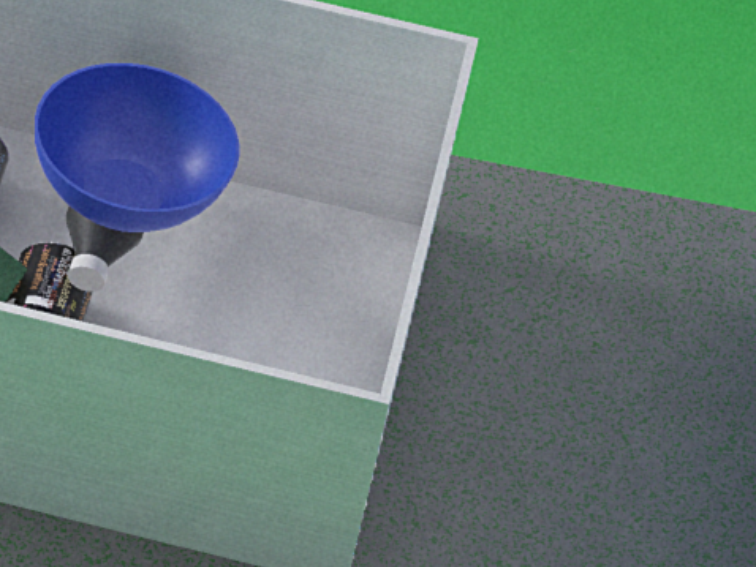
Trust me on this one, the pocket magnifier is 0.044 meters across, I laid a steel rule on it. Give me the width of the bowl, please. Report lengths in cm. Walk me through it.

Distance from the camera ≈ 298.5 cm
Edges: (37, 147), (238, 147)
Size in the image = 238 - 37 = 201 px
Focal length ≈ 3780 px
Real size = distance from the camera · size in the image / focal length = 298.5 · 201 / 3780 = 15.9 cm
